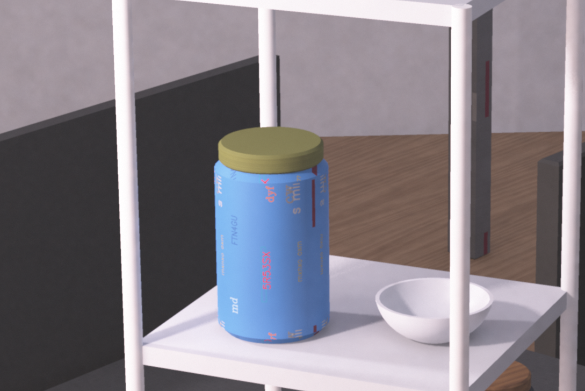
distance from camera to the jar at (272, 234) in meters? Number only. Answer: 1.91
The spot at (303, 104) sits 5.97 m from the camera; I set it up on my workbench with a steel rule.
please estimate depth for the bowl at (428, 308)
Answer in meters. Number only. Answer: 2.11
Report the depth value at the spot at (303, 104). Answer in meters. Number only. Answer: 5.97
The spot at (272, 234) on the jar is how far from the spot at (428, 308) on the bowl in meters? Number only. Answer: 0.16
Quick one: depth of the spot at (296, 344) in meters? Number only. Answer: 2.06
